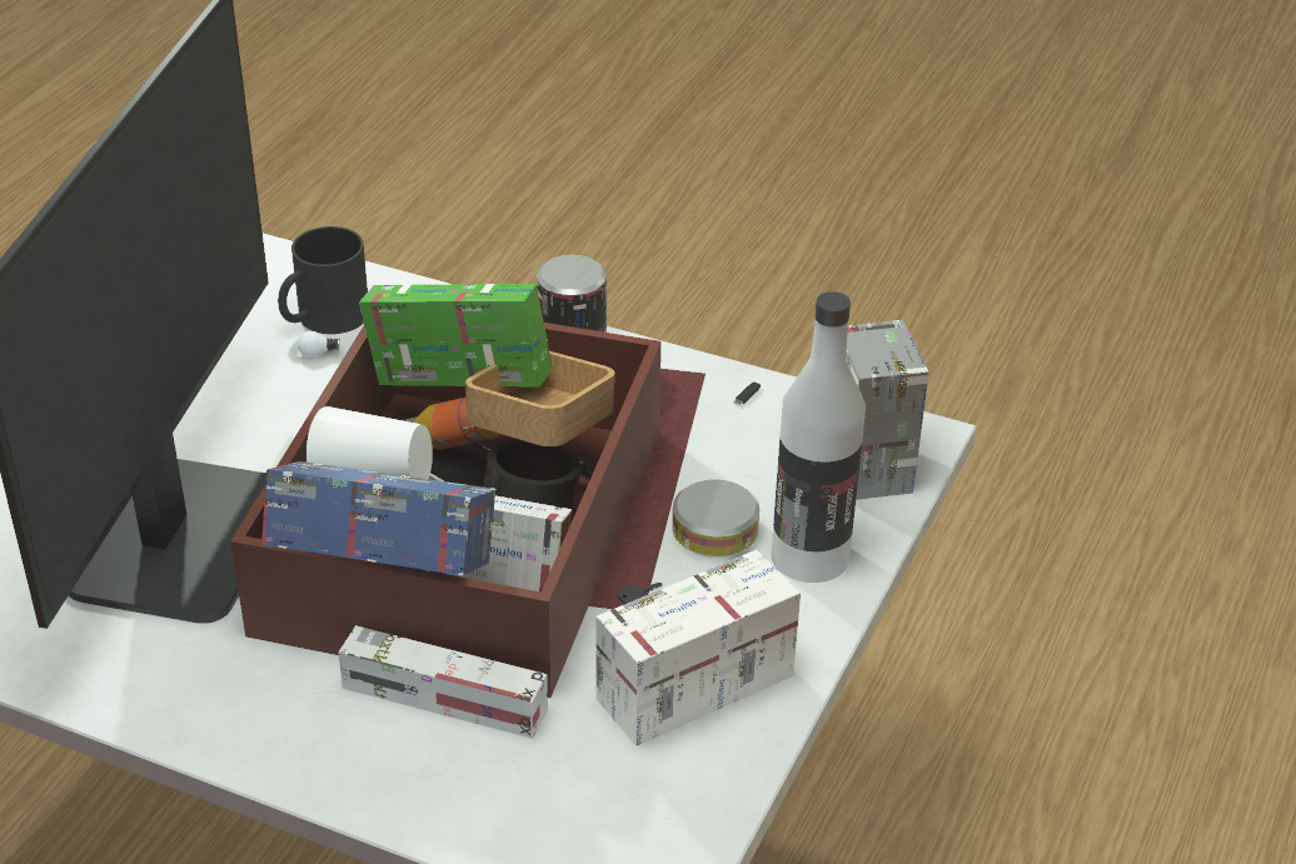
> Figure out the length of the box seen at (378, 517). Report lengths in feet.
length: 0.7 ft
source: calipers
0.7 ft end to end.
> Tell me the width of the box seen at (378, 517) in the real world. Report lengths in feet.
0.3 ft
